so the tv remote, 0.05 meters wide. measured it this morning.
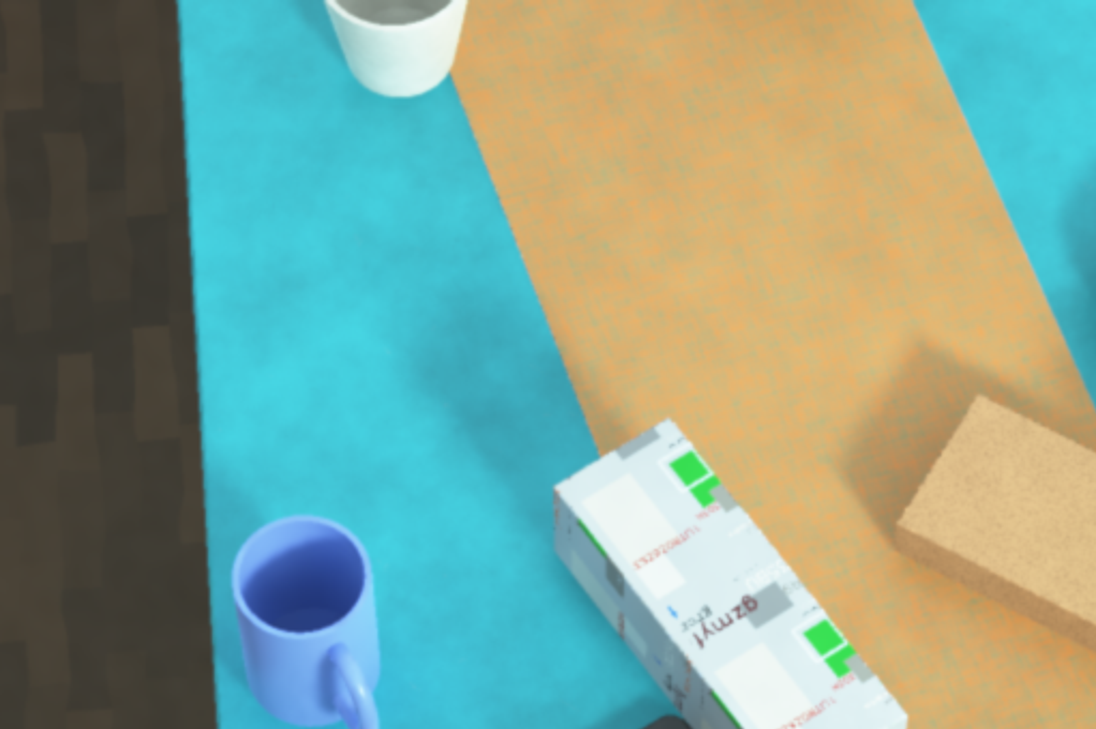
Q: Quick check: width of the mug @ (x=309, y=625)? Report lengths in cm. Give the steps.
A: Depth ≈ 232.4 cm
Edge pixels: (242, 637), (376, 624)
Span in pixels = √((376 − 242)² + (637 − 624)²) = 135 px
Focal length ≈ 4720 px
Physical span = depth × span in pixels ÷ focal length = 232.4 × 135 ÷ 4720 = 6.6 cm
